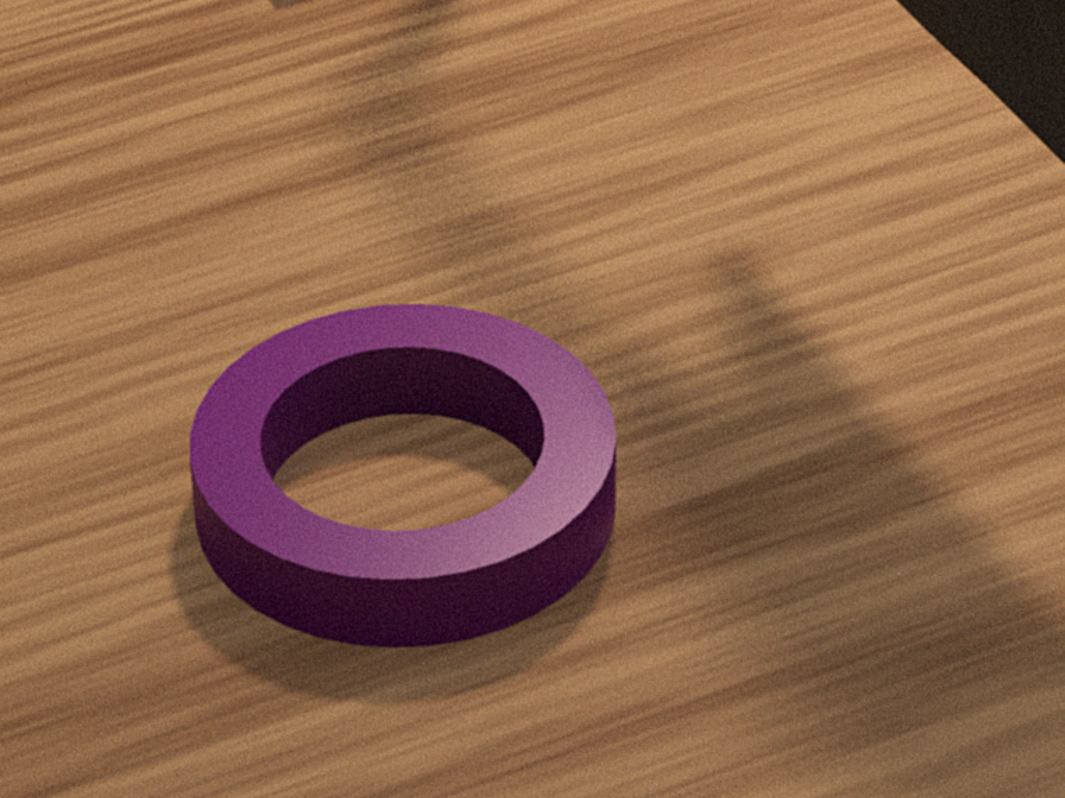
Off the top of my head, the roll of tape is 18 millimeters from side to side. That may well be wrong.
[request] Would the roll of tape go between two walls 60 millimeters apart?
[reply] No
